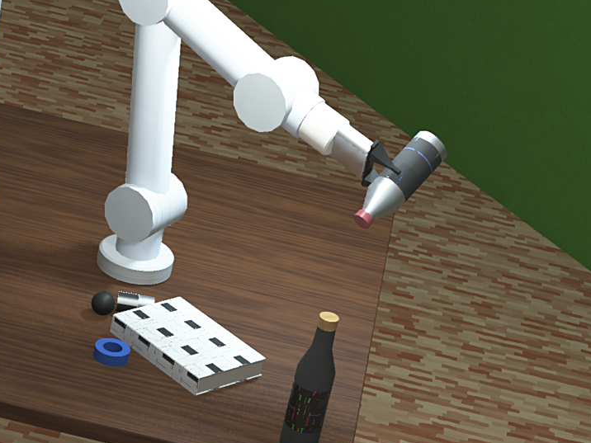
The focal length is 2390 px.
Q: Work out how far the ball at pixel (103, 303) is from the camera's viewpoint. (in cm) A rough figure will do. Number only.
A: 393
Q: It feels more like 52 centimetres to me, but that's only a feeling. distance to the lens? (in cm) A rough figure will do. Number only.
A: 393
